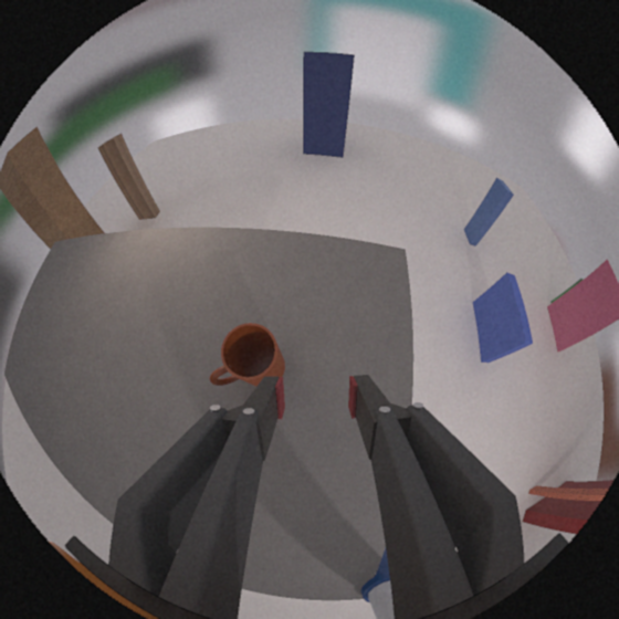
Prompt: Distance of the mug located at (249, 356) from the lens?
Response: 0.329 meters.

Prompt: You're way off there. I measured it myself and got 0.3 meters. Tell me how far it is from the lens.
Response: 0.3 meters.

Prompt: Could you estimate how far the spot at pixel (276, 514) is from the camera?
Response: 0.202 meters.

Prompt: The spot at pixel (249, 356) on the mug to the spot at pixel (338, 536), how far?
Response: 0.307 meters.

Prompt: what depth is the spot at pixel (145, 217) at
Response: 1.527 meters.

